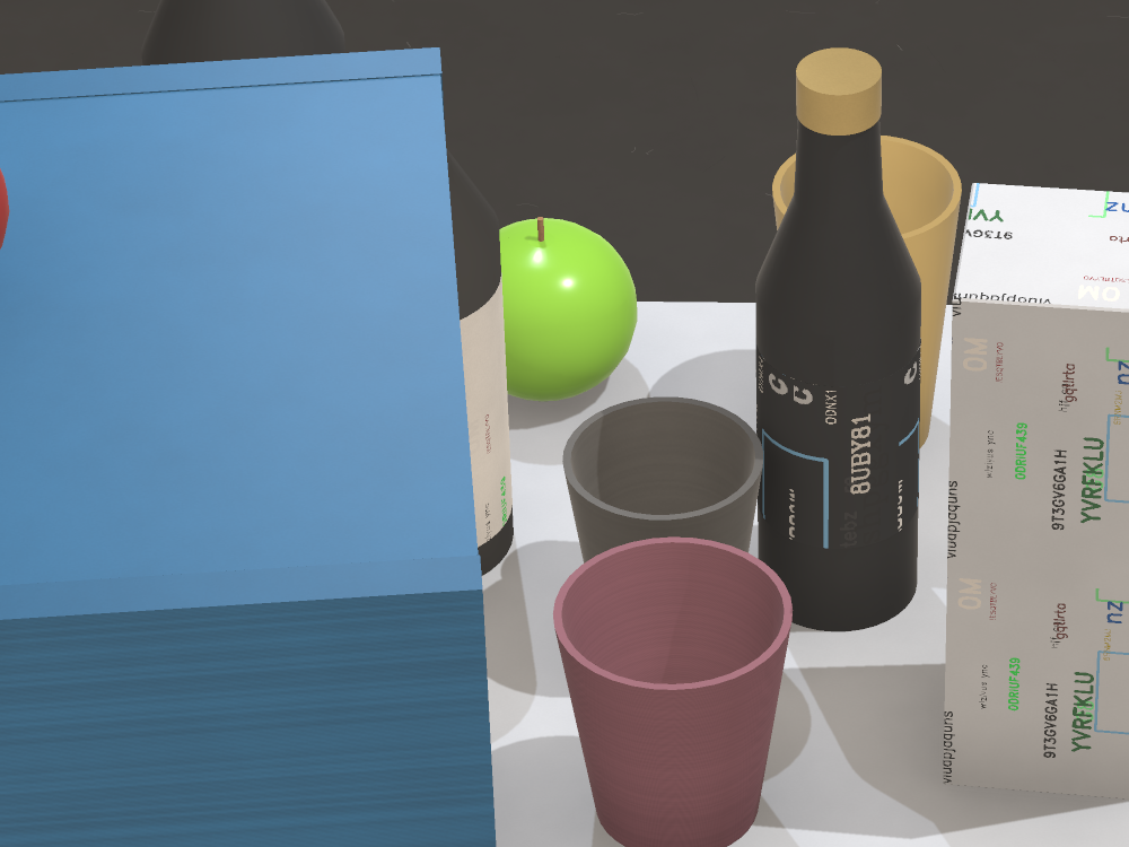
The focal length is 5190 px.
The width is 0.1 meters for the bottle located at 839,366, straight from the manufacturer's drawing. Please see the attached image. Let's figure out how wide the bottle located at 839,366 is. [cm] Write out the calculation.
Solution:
Real size = 10.0 cm, as given
There's nothing to calculate: the width is 10.0 cm.
